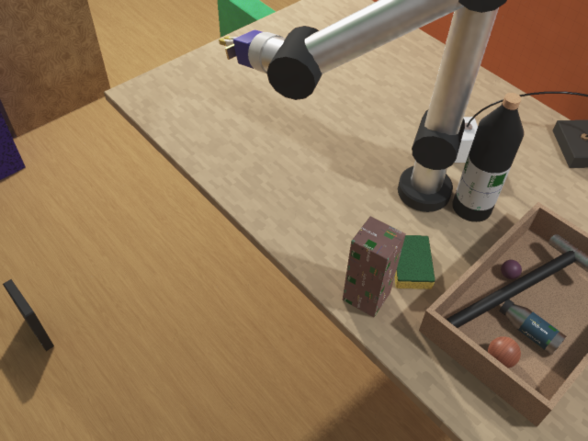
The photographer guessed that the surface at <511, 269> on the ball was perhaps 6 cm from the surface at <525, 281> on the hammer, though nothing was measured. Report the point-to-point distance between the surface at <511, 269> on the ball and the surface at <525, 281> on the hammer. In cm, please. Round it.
They're about 5 cm apart.
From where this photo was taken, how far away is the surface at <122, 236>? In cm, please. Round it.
Roughly 249 cm.
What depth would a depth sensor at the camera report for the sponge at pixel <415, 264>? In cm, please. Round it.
125 cm, roughly.
